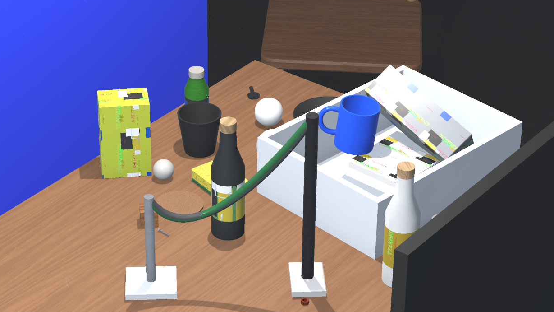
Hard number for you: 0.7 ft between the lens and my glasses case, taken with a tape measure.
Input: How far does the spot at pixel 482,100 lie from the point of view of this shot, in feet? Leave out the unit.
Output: 17.8
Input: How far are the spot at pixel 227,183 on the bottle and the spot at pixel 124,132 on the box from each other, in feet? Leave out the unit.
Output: 0.9
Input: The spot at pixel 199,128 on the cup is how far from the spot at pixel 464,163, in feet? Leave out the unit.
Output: 1.7
